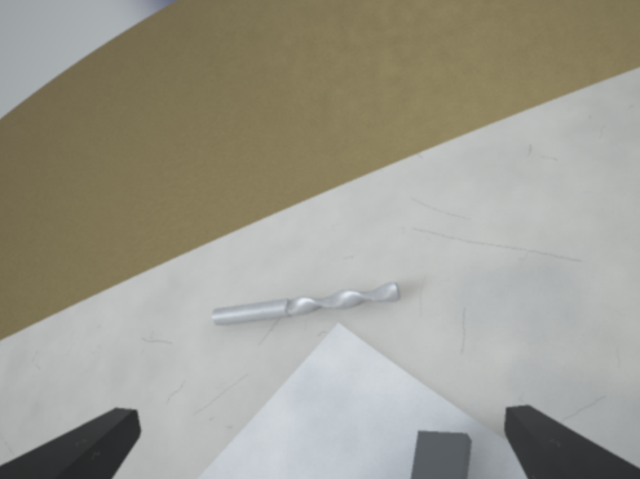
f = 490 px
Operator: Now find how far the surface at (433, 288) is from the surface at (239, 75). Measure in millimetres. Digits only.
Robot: 2417
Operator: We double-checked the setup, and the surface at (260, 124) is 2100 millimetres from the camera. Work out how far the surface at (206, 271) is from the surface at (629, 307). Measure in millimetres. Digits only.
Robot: 250
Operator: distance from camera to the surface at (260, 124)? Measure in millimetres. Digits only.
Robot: 2100
